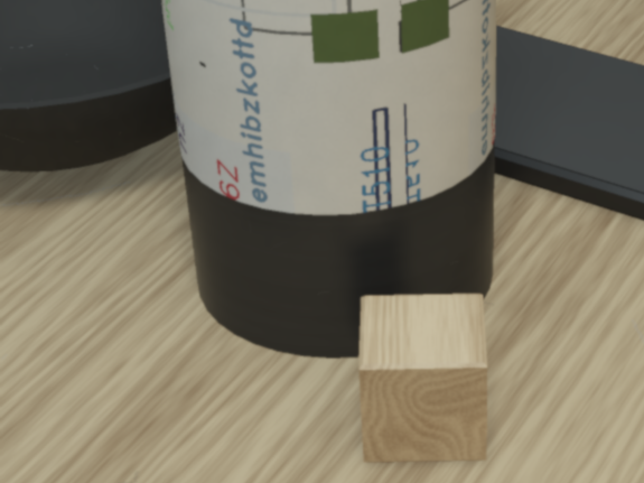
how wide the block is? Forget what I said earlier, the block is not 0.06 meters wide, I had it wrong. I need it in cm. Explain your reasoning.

Distance from the camera ~ 35.1 cm
Opposite edges: (360, 379), (486, 377)
Size in pixels = sqrt((486 - 360)**2 + (379 - 377)**2) = 126 px
Focal length ~ 1660 px
Physical size = distance from the camera * size in pixels / focal length = 35.1 * 126 / 1660 = 2.7 cm
